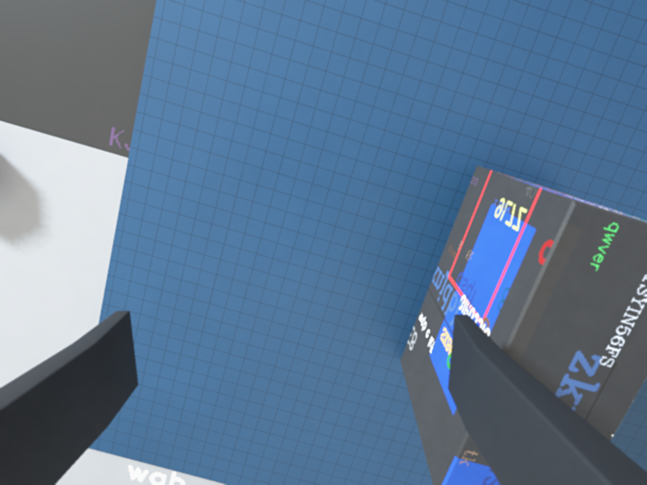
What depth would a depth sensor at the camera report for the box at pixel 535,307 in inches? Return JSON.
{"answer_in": 5.1}
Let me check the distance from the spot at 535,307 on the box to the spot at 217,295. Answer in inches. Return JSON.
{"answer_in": 5.9}
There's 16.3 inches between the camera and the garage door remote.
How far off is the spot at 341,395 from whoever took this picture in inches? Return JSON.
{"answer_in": 9.5}
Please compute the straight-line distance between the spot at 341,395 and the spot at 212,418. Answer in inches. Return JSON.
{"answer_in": 2.8}
